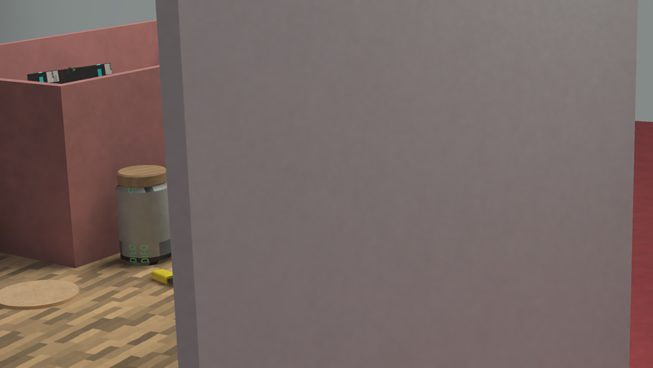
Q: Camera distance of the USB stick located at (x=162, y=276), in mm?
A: 1469 millimeters
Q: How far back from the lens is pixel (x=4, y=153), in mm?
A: 1578 millimeters
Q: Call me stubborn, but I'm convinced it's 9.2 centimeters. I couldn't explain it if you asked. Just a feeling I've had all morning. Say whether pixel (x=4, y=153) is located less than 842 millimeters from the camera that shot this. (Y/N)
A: N
